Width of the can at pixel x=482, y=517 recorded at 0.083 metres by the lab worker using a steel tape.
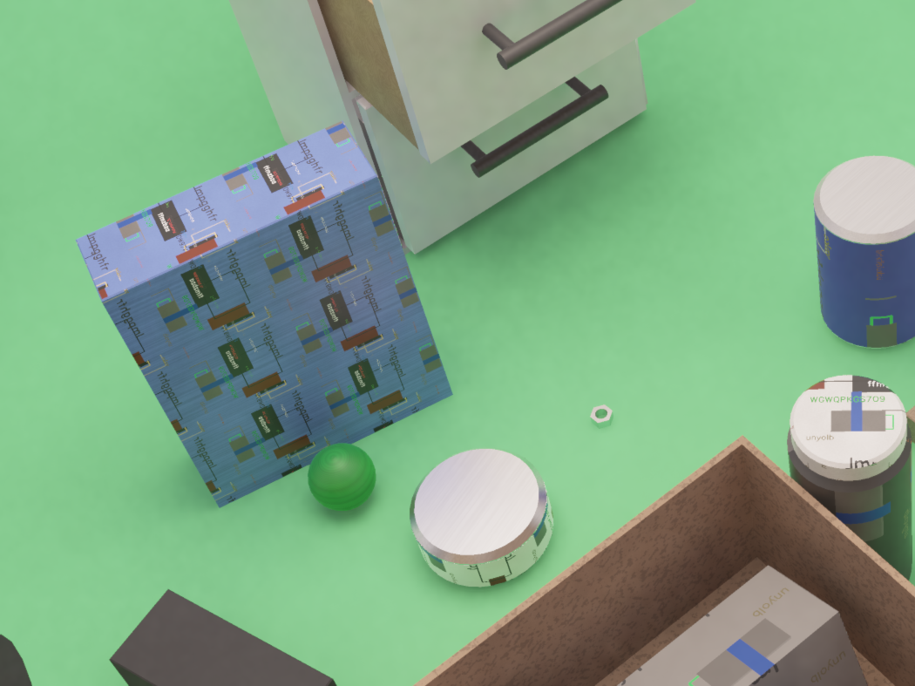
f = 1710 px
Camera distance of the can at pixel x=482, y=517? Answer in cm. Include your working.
Actual size ≈ 8.3 cm, as given
Edges: (418, 543), (546, 490)
Size in the image = √((546 − 418)² + (543 − 490)²) = 139 px
Distance from the camera = focal length × actual size ÷ size in the image = 1710 × 8.3 ÷ 139 = 102.1 cm
